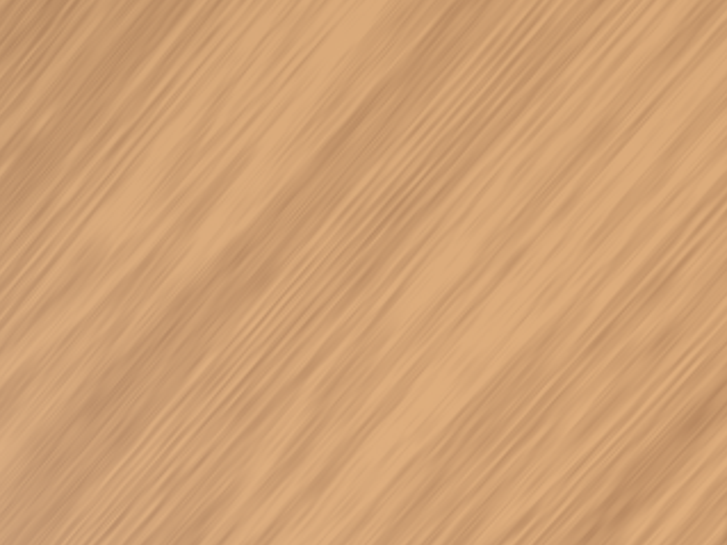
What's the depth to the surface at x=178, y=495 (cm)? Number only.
28.7
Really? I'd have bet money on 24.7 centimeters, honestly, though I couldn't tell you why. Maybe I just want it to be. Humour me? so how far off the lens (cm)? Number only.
28.7
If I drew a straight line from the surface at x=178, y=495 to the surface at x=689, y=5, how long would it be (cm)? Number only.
15.8
